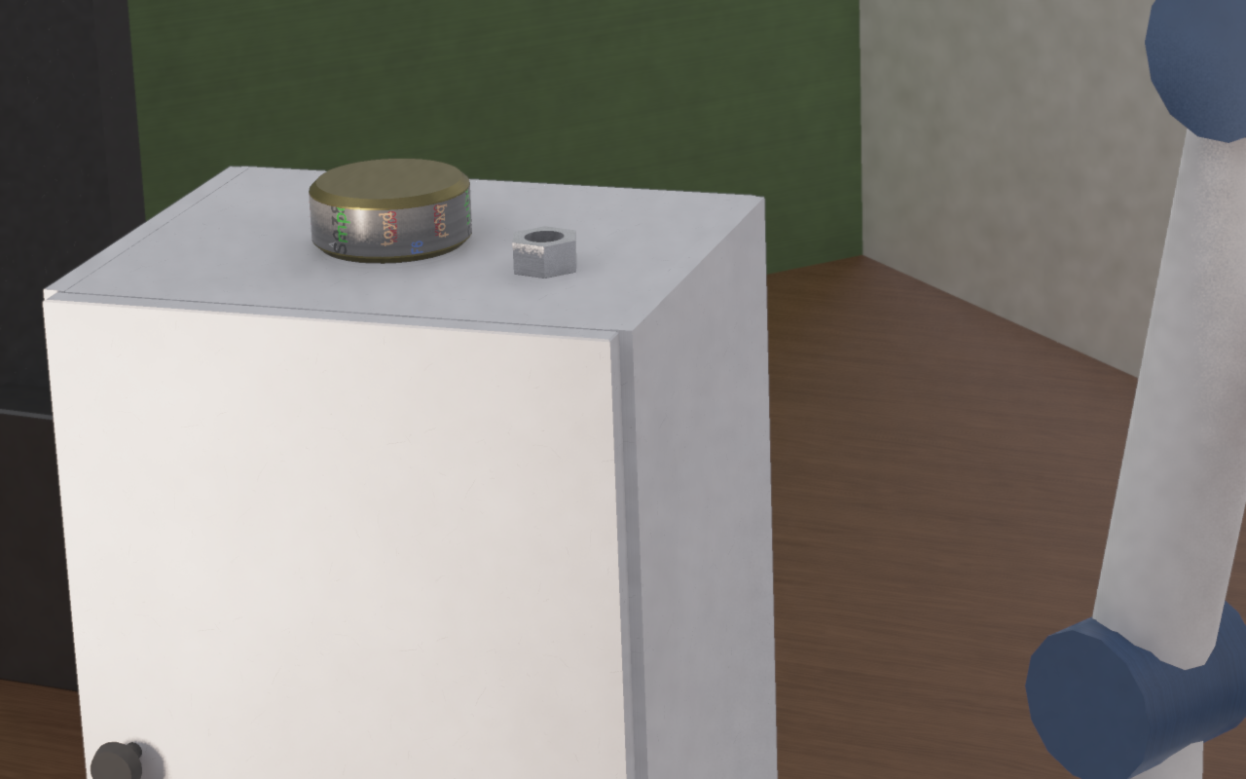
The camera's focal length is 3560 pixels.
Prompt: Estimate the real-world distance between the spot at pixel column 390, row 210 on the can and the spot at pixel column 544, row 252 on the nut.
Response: 0.09 m.

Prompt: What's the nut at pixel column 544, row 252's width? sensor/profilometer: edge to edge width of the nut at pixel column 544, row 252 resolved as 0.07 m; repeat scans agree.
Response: 0.07 m.

